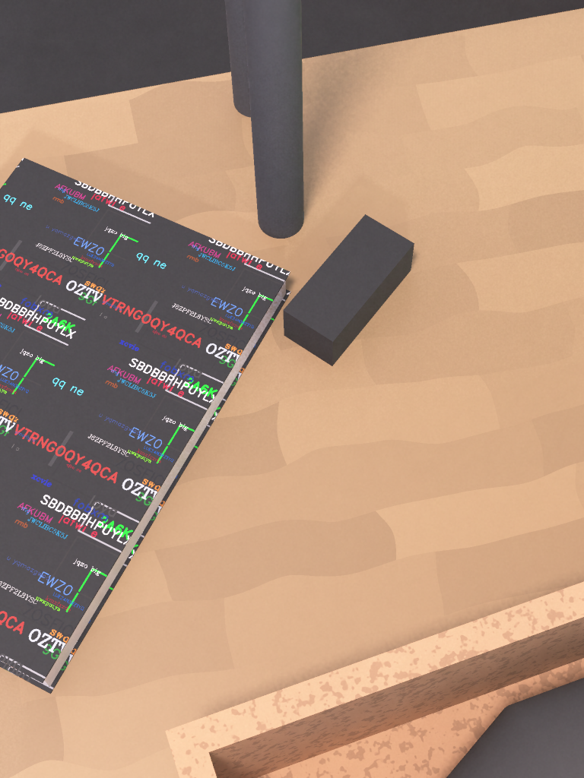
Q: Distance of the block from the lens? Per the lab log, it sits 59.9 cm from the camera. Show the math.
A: Depth = 59.9 cm (your figure)
Answer: 59.9 cm
